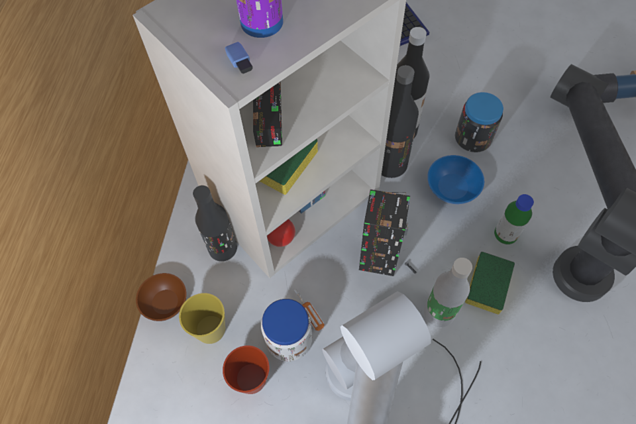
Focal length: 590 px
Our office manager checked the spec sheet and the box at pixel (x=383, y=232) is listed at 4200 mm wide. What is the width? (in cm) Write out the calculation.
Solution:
4200 mm can't be right, so I'll go by the picture.
Distance ≈ 103.4 cm
Edges: (363, 229), (404, 236)
Apparent size = sqrt((404 - 363)^2 + (236 - 229)^2) = 42 px
Real size = distance * apparent size / focal length = 103.4 * 42 / 590 = 7.4 cm
